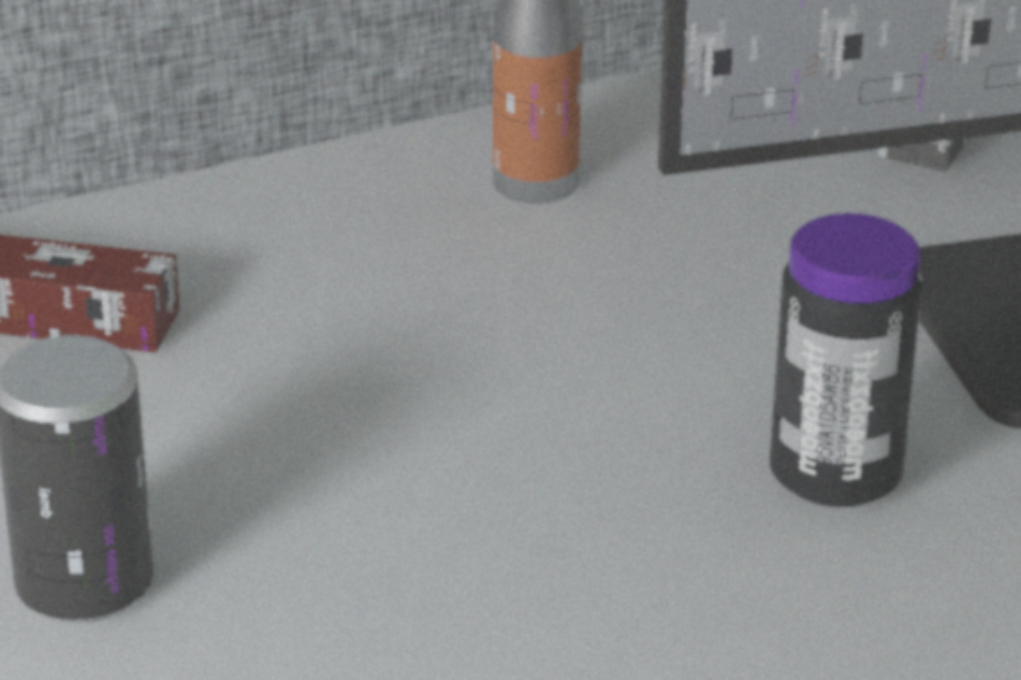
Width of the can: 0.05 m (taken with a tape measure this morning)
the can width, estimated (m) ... 0.05
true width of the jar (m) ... 0.05
